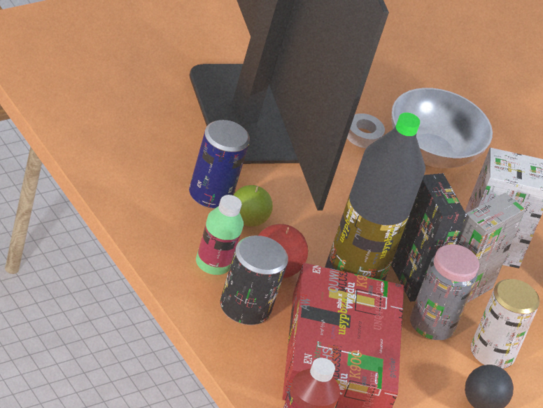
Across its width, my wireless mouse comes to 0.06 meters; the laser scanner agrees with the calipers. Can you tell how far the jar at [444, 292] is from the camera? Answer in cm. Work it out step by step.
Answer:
Actual size ≈ 6.6 cm
Opposite edges: (422, 283), (467, 301)
Apparent size = √((467 - 422)² + (301 - 283)²) = 48 px
Focal length ≈ 2340 px
Distance = focal length × actual size / apparent size = 2340 × 6.6 / 48 = 321.8 cm
